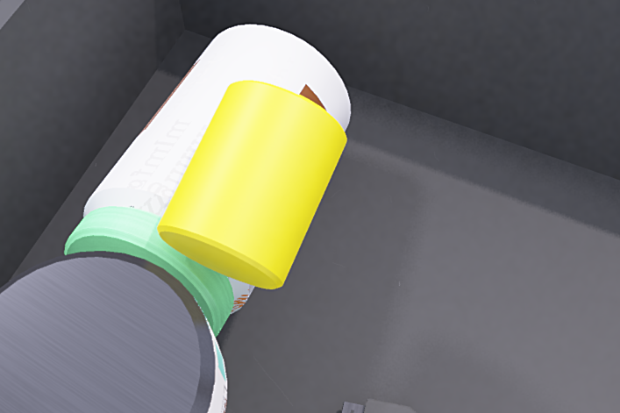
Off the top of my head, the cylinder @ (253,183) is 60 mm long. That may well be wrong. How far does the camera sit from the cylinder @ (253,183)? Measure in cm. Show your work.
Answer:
Physical size ≈ 6.8 cm
Opposite edges: (213, 269), (299, 96)
Size in pixels = sqrt((299 - 213)^2 + (269 - 96)^2) = 193 px
Focal length ≈ 1030 px
Depth = focal length * physical size / size in pixels = 1030 * 6.8 / 193 = 36.3 cm
